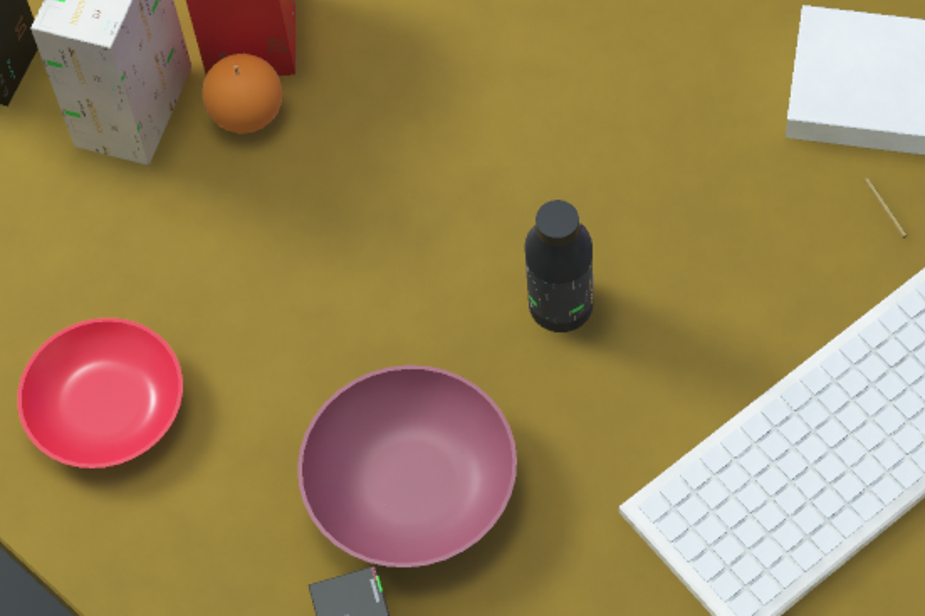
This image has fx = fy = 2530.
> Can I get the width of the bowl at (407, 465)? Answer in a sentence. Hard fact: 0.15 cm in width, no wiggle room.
That 0.15 cm doesn't fit this picture. I'd estimate 0.15m.
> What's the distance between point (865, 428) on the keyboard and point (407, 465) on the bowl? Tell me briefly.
About 0.33m, straight-line.
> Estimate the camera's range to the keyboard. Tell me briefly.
Approximately 1.79m.
